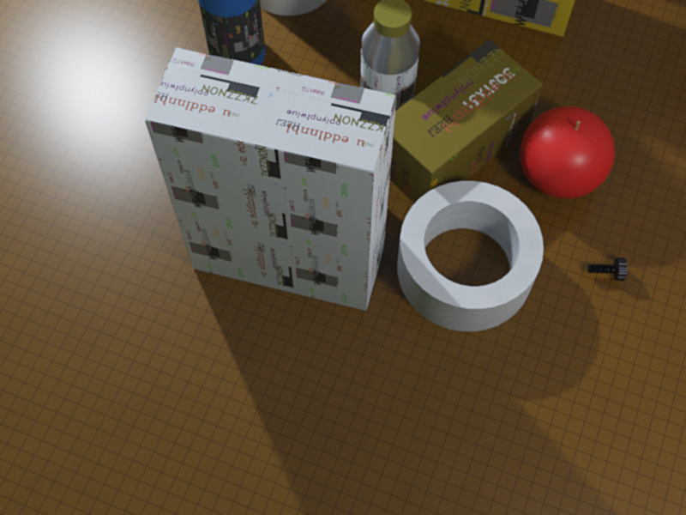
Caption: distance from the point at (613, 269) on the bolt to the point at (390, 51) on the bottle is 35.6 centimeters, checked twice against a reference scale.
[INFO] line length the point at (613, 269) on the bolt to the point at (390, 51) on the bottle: 35.6 centimeters
